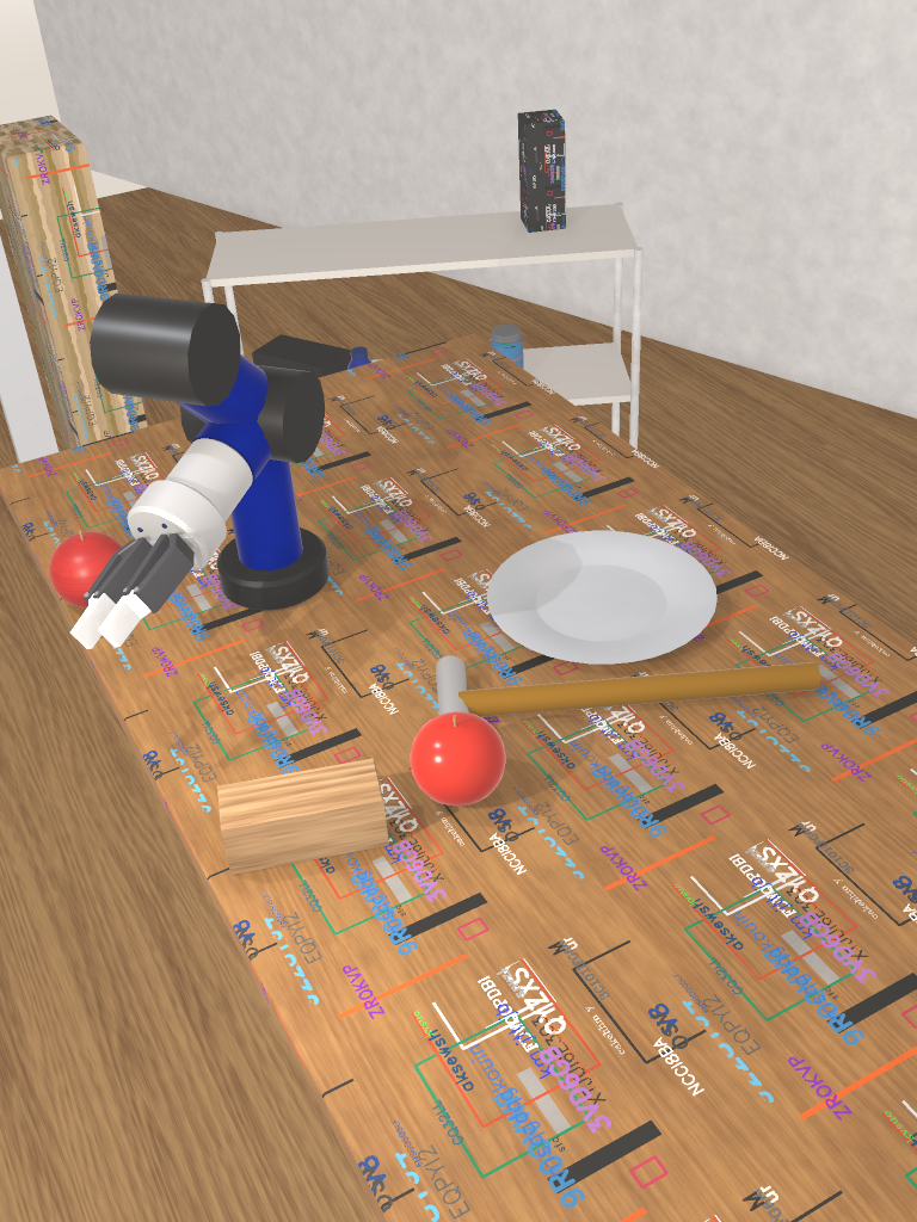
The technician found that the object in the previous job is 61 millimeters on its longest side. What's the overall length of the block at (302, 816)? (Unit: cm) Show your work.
Distance ~ 101.4 cm
Opposite edges: (221, 831), (382, 802)
Span in the image = sqrt((382 - 221)**2 + (831 - 802)**2) = 164 px
Focal length ~ 1310 px
Actual span = distance * span in the image / focal length = 101.4 * 164 / 1310 = 12.7 cm
